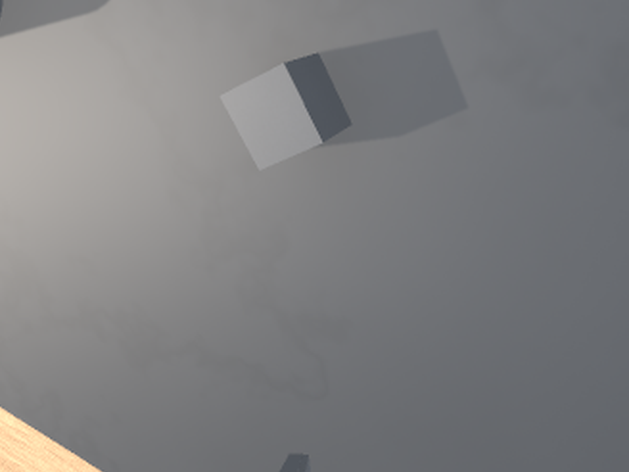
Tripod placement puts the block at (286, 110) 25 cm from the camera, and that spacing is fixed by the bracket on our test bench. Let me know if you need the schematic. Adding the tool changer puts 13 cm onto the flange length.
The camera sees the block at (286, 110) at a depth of 25 cm.
